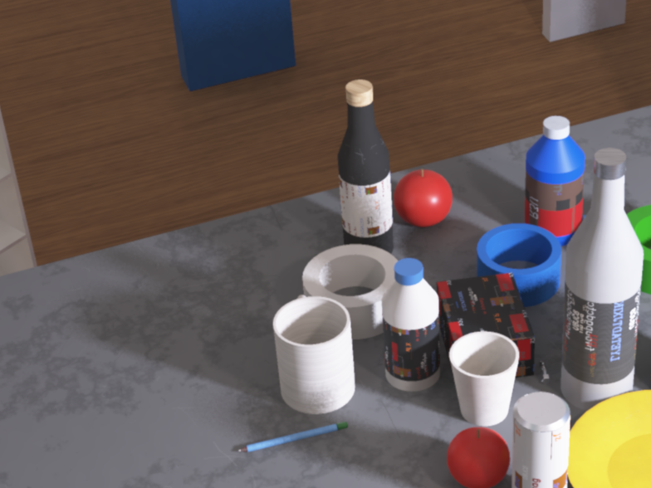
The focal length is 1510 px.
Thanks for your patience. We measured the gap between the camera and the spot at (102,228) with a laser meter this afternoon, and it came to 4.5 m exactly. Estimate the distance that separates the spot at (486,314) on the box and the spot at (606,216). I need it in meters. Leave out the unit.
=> 0.3
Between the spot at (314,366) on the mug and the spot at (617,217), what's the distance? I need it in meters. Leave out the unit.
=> 0.45
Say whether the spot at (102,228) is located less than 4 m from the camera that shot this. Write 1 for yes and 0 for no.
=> 0
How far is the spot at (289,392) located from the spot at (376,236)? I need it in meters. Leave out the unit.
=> 0.34
